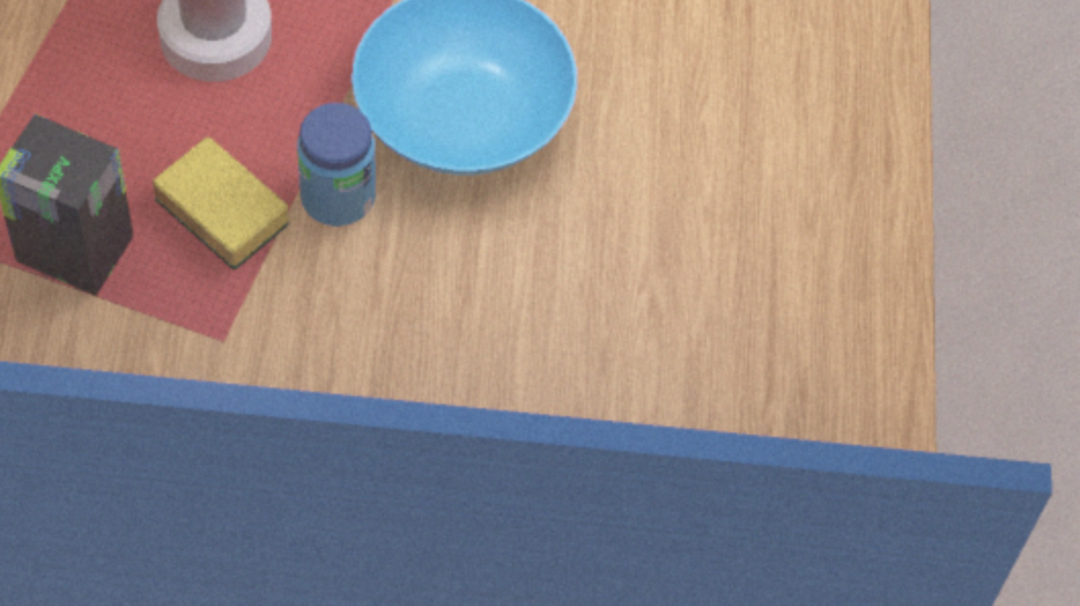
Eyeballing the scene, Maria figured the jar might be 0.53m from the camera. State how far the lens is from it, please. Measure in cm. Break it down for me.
True span ~ 5.9 cm
Edge pixels: (299, 164), (374, 164)
Span in the image = 374 - 299 = 75 px
Focal length ~ 2430 px
Depth = focal length * true span / span in the image = 2430 * 5.9 / 75 = 191.2 cm
